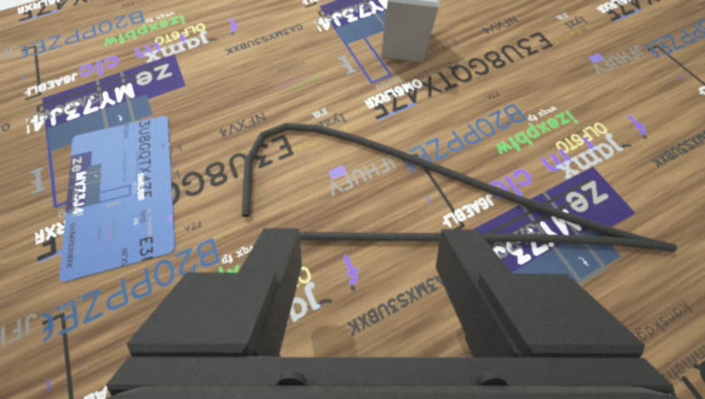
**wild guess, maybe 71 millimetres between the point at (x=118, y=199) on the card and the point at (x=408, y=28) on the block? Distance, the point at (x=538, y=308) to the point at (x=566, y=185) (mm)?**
about 121 millimetres

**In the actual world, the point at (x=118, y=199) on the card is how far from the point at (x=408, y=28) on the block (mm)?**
about 187 millimetres

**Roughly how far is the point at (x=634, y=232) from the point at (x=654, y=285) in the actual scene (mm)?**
about 26 millimetres

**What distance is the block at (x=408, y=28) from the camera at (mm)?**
about 162 millimetres

